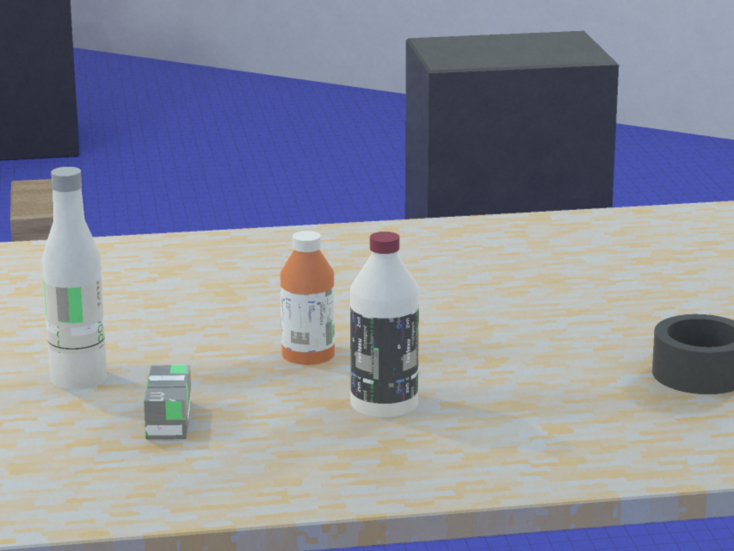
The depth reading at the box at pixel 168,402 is 1.95 m.
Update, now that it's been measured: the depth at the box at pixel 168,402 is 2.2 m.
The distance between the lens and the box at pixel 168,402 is 2.2 m.
